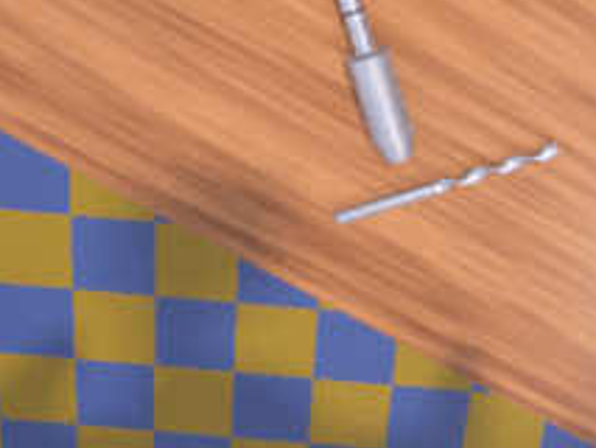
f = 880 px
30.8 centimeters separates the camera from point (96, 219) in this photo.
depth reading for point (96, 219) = 30.8 centimeters
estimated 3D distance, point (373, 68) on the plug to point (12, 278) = 15.1 centimeters
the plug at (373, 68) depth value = 25.9 centimeters
